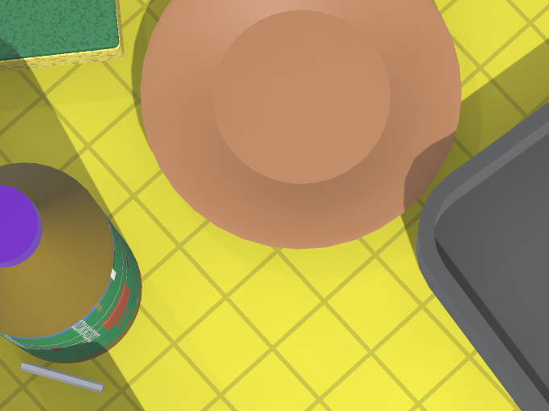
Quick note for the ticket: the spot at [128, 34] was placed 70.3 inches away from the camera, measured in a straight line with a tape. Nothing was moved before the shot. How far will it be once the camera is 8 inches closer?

62.3 inches.

